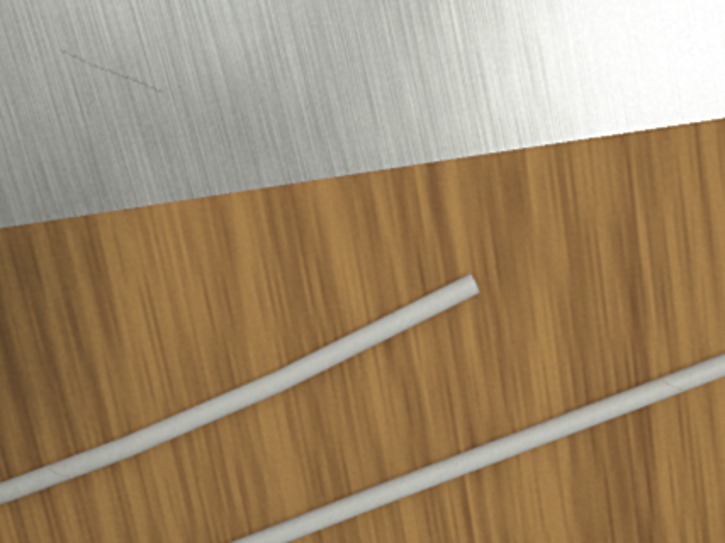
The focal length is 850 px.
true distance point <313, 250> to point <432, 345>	41 mm
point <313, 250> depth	230 mm
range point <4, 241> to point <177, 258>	46 mm
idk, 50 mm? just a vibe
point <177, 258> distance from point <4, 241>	46 mm
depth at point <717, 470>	228 mm
